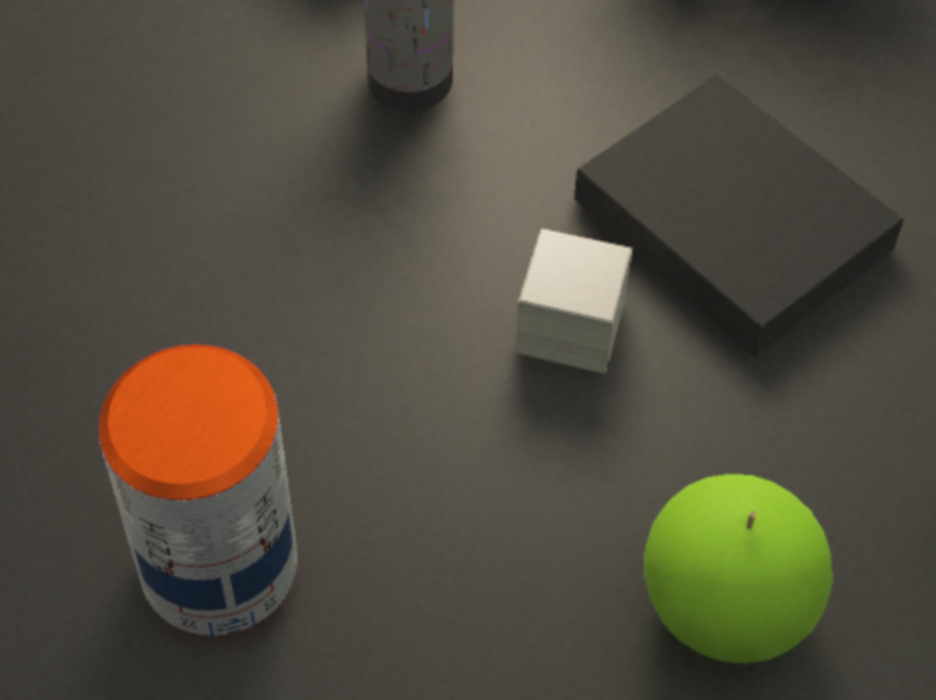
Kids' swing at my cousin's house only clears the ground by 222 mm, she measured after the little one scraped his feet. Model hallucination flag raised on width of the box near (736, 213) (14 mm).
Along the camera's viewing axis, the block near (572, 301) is 758 mm out.
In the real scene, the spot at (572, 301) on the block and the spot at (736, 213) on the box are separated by 105 mm, point to point.
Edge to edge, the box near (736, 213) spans 123 mm.
